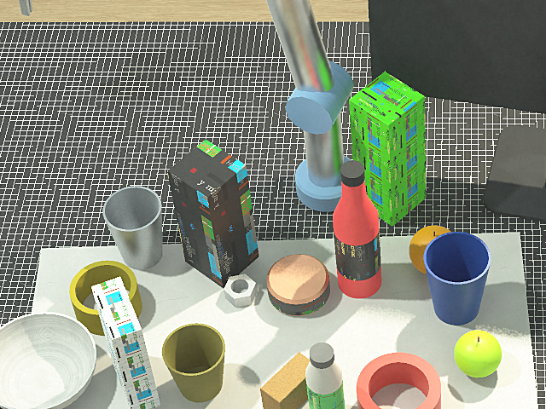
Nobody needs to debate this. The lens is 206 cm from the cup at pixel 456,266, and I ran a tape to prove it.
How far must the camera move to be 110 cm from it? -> 96 cm
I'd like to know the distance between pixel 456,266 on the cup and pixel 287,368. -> approx. 27 cm
